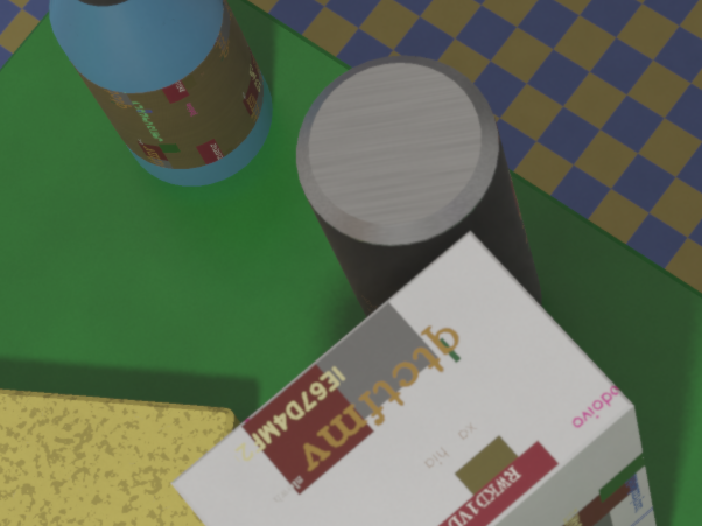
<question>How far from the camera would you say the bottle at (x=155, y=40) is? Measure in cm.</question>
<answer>65.6 centimetres</answer>
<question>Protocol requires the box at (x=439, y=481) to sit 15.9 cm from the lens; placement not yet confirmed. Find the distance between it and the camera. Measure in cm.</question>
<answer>51.8 centimetres</answer>
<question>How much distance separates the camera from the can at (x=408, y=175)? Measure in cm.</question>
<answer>58.7 centimetres</answer>
